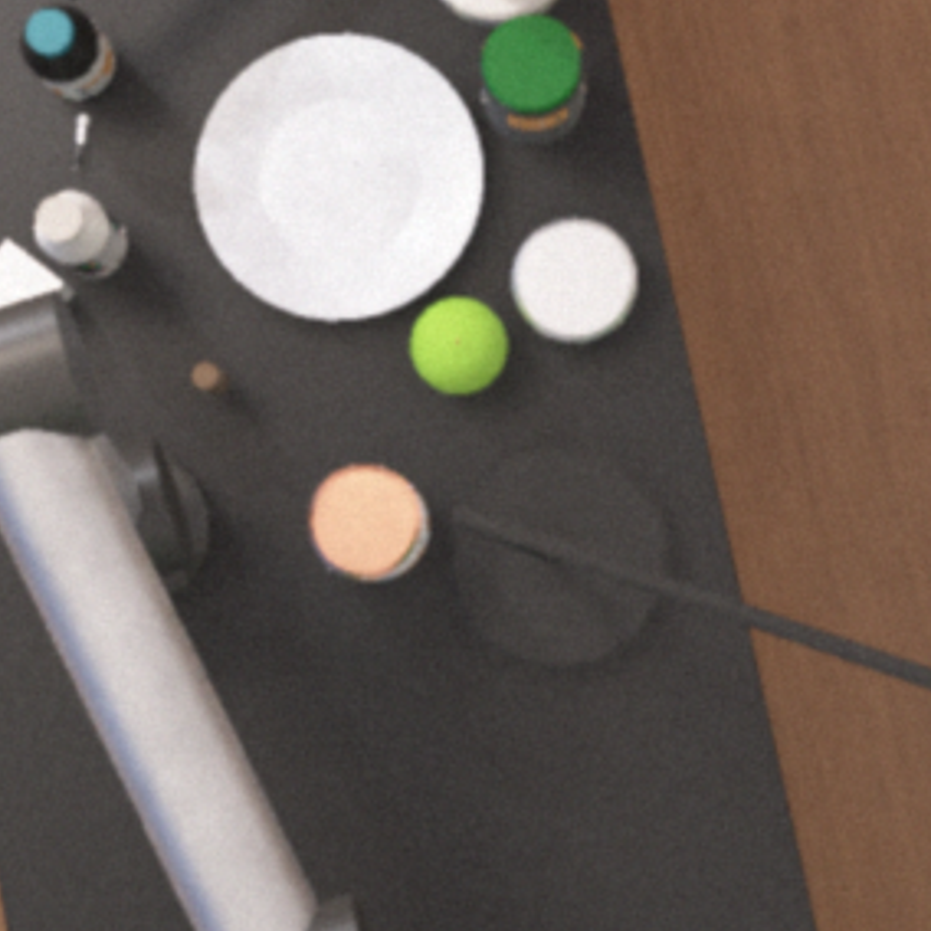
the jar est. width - 0.07 meters
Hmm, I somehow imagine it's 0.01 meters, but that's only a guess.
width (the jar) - 0.07 meters
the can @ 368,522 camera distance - 1.89 meters
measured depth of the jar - 1.91 meters
